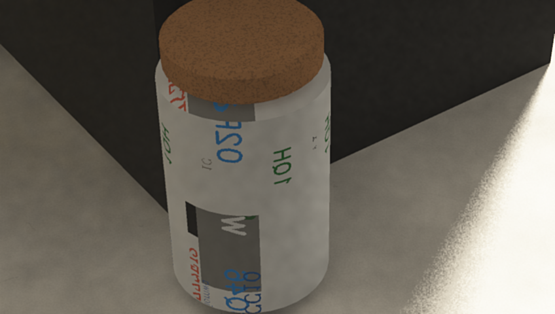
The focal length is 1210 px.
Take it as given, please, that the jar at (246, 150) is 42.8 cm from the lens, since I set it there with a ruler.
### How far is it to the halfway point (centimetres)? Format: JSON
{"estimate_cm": 21.4}

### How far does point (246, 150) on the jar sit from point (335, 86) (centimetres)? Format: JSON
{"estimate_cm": 11.7}

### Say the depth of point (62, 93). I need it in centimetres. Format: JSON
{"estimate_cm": 58.9}

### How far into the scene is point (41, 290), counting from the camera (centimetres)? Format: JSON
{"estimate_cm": 49.7}

